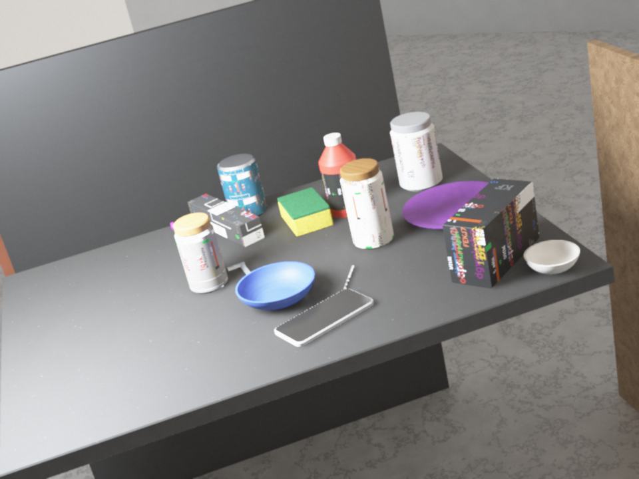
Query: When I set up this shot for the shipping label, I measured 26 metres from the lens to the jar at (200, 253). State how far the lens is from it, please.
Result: 26 metres can't be right. It looks like about 1.6 metres.
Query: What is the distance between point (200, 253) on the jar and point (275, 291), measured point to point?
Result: 0.14 metres
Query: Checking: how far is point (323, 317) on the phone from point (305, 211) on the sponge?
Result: 0.33 metres
